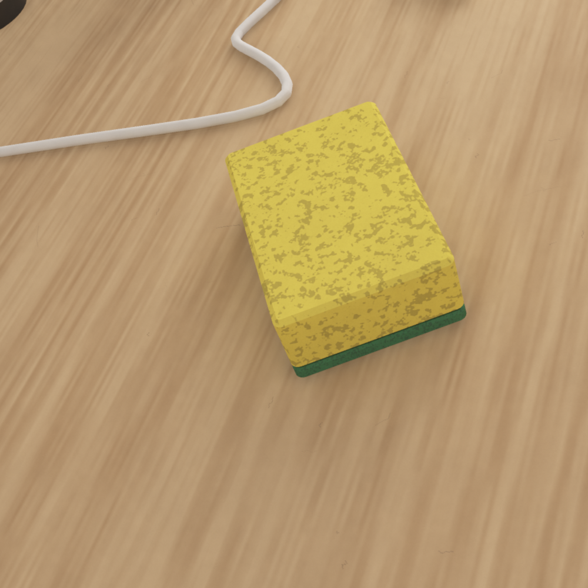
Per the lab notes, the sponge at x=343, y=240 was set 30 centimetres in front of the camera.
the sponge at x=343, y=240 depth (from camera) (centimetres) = 30
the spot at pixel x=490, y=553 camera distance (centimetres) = 25.1
